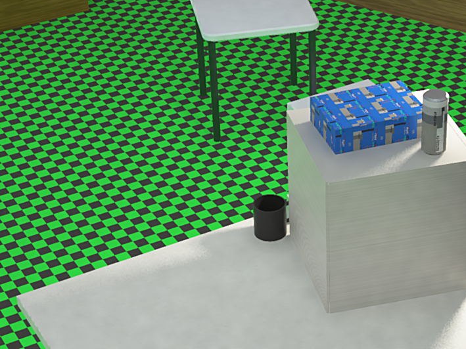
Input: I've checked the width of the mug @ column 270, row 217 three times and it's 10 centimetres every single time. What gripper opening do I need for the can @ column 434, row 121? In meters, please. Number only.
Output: 0.06
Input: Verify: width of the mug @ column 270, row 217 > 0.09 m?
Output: Yes
